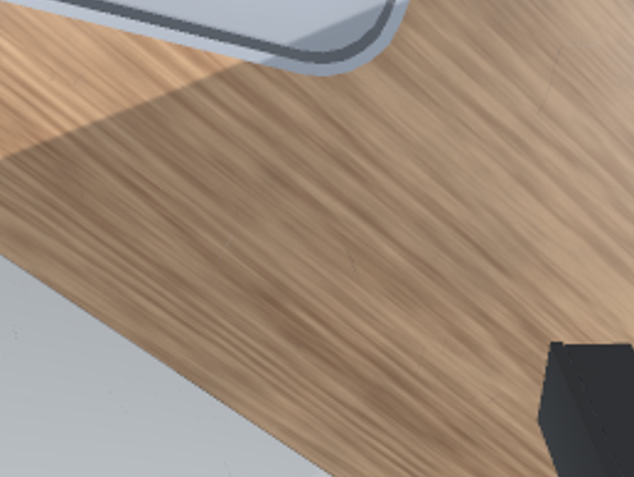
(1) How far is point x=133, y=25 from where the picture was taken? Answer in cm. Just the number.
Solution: 41.4
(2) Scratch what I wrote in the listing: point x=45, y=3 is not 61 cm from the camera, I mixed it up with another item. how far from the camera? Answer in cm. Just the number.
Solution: 40.5
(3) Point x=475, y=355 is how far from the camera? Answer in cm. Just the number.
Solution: 54.9
